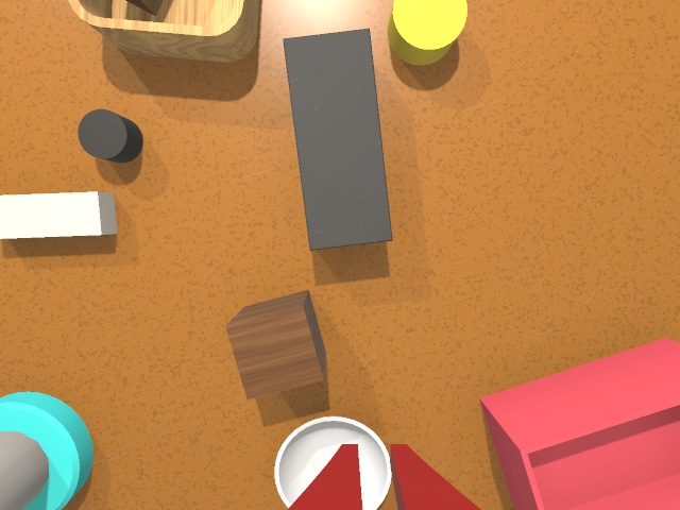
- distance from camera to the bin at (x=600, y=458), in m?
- 0.315 metres
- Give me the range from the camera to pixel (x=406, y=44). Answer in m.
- 0.265 metres
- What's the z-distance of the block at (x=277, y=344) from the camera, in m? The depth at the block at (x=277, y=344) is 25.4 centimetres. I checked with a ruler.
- 0.254 metres
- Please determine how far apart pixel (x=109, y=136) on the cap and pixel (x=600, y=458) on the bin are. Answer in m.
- 0.407 metres
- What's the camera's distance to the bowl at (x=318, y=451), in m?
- 0.312 metres
